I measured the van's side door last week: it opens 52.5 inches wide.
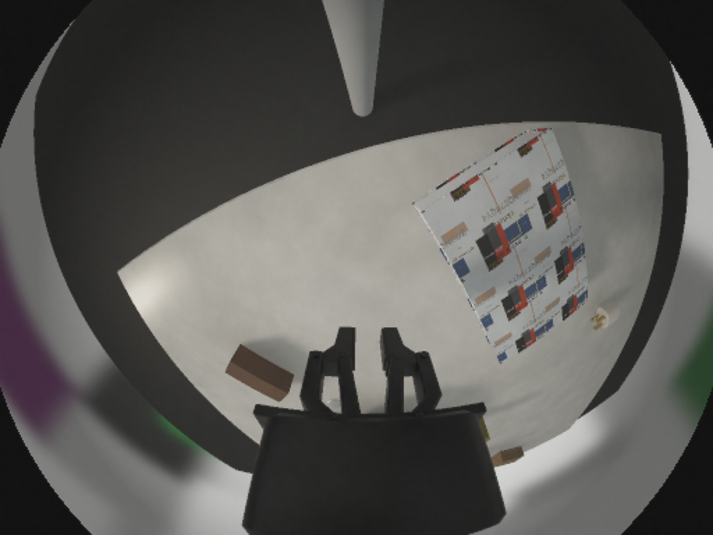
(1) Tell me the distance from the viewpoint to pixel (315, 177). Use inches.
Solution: 6.1 inches
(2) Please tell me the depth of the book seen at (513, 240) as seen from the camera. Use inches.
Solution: 5.3 inches
